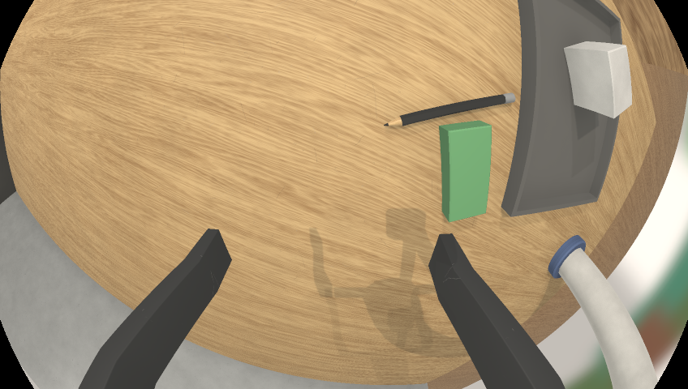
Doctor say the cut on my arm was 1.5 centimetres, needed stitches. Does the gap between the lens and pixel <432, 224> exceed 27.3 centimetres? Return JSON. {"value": false}
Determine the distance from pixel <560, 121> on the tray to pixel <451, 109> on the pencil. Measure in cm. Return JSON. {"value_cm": 15.1}
